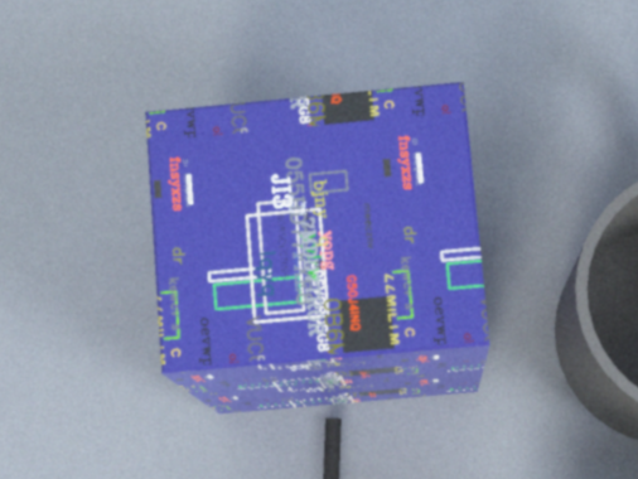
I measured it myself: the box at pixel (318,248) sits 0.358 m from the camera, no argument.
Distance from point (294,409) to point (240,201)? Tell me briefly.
Measured in 3D, the distance from point (240,201) to point (294,409) is 0.105 m.
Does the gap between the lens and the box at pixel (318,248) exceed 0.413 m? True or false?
false
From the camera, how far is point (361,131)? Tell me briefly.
Point (361,131) is at a depth of 0.362 m.
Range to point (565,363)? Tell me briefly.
Point (565,363) has a depth from the camera of 0.436 m.
